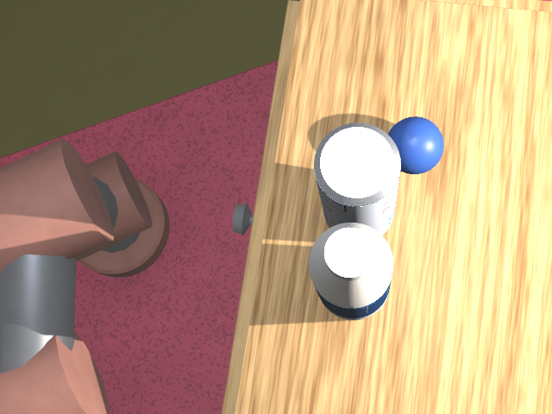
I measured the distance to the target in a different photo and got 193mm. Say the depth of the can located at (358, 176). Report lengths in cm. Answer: about 51.4 centimeters
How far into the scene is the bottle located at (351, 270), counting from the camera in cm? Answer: about 49.7 centimeters
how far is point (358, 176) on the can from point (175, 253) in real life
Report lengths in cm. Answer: about 52.8 centimeters
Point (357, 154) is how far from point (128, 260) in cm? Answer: about 51.7 centimeters
